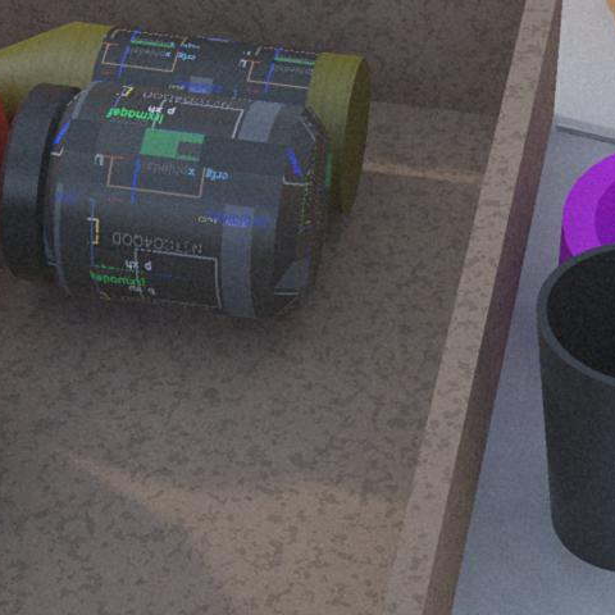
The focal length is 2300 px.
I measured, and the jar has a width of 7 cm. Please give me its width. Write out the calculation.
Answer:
True size = 7.0 cm, as given
So the width is 7.0 cm.
